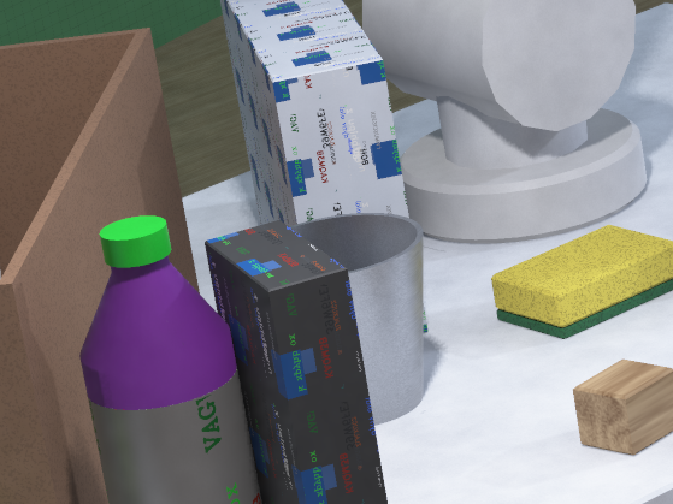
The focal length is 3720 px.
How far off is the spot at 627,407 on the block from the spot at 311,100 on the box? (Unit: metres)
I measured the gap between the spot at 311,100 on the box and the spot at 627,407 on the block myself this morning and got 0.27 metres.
0.27 metres
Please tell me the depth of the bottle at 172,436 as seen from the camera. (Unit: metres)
1.68 metres
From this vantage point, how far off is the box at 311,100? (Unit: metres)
1.96 metres
